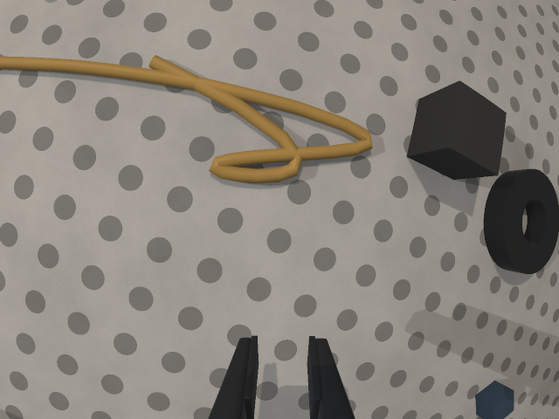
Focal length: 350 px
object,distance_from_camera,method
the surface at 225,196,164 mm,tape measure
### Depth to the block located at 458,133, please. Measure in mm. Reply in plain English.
It's 151 mm away.

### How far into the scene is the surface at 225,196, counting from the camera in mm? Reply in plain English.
That's 164 mm.

